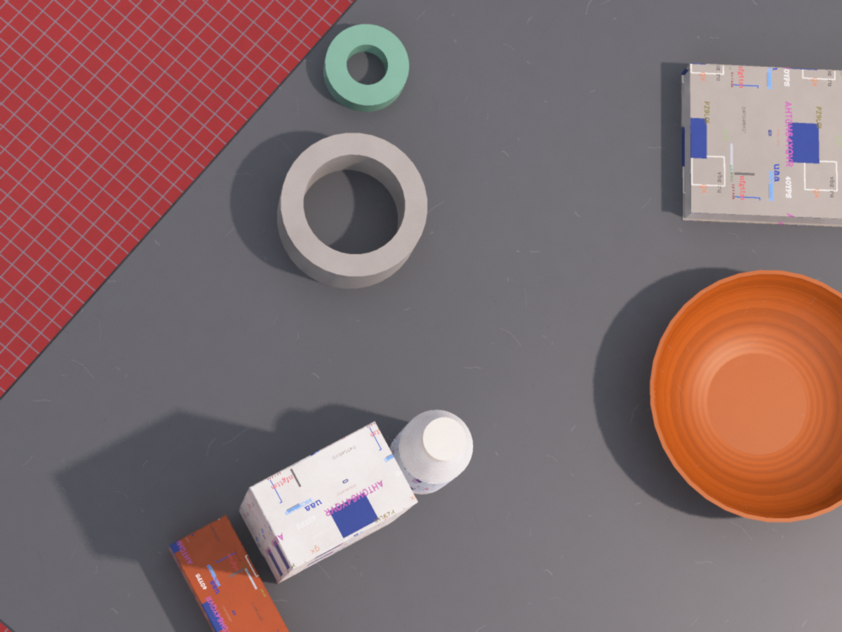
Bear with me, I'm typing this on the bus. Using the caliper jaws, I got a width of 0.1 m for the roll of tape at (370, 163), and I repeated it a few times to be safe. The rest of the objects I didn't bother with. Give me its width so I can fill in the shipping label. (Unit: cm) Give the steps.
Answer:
True span ≈ 10.0 cm (given)
No estimate is needed, so the answer is 10.0 cm.
